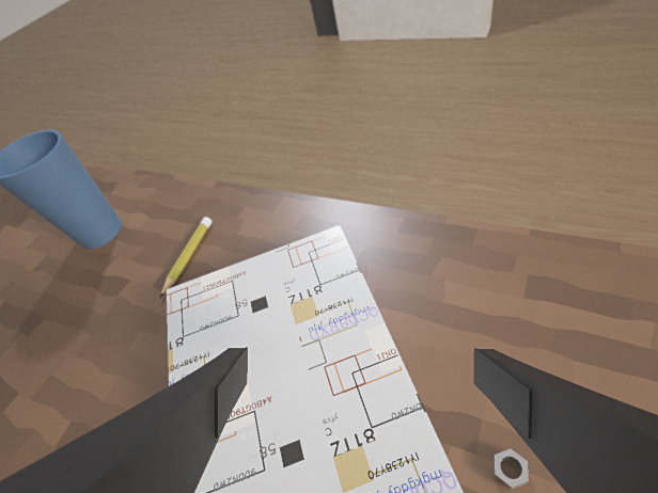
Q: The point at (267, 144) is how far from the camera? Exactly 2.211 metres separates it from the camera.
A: 2.211 metres
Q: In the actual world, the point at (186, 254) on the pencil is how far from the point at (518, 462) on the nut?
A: About 0.376 metres
